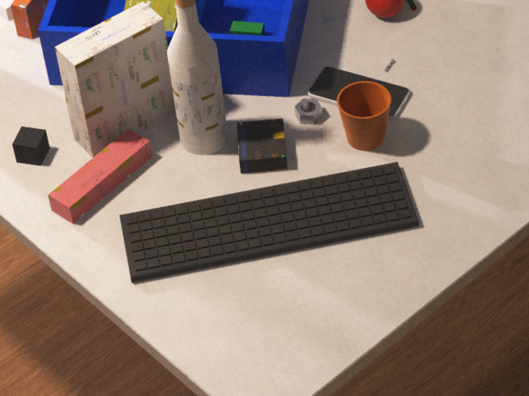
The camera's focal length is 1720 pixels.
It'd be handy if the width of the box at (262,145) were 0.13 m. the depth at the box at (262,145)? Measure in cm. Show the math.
Actual span ≈ 7.2 cm
Opposite edges: (238, 148), (284, 143)
Span in the image = sqrt((284 - 238)^2 + (148 - 143)^2) = 46 px
Depth = focal length * actual span / span in the image = 1720 * 7.2 / 46 = 269.2 cm
